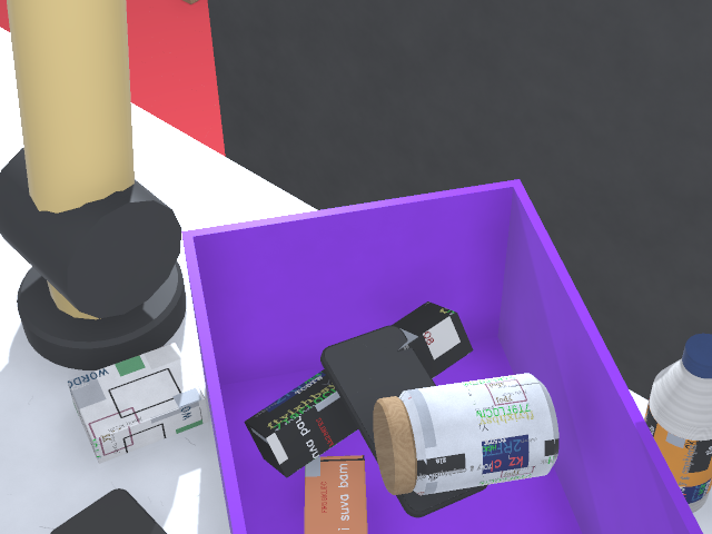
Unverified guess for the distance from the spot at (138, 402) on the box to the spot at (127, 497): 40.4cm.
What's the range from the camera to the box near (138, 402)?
Around 91.4cm
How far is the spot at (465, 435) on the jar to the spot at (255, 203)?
Around 45.3cm
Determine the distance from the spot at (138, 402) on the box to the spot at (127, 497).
Around 7.8cm
